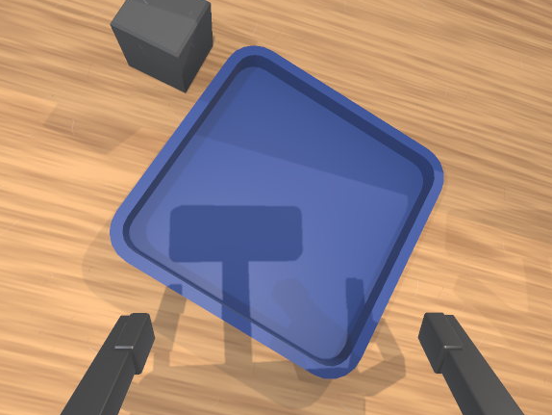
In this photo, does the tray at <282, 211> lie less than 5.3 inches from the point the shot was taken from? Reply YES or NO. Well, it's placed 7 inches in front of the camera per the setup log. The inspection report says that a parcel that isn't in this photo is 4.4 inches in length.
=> NO.
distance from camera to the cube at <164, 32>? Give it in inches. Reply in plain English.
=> The camera is 6 inches from the cube at <164, 32>.
